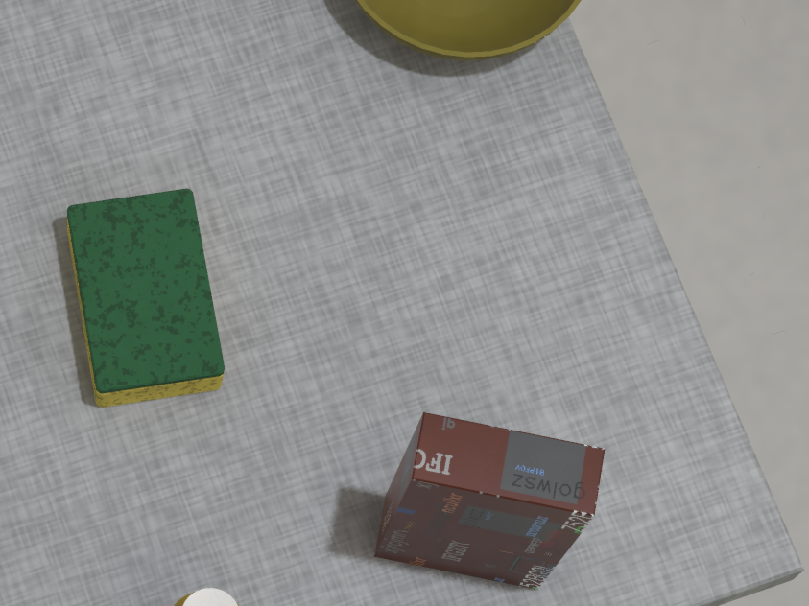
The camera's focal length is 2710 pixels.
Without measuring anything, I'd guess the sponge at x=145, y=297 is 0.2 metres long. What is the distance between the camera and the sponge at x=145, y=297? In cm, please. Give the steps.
Real span ≈ 11.5 cm
Edge pixels: (128, 196), (162, 397)
Span in pixels = √((162 − 128)² + (397 − 196)²) = 204 px
Depth = focal length × real span / span in pixels = 2710 × 11.5 / 204 = 152.8 cm
